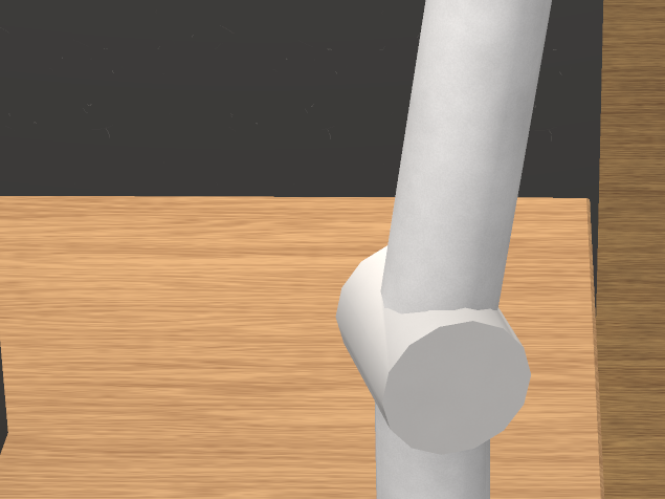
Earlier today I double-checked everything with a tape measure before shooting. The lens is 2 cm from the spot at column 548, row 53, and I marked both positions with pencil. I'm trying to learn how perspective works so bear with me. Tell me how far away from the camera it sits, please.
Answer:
That 2 cm doesn't fit this picture. I'd estimate 2 meters.
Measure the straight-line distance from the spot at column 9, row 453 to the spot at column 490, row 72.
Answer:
Approx. 0.4 meters.
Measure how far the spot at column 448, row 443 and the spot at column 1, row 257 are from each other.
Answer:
Approx. 0.5 meters.
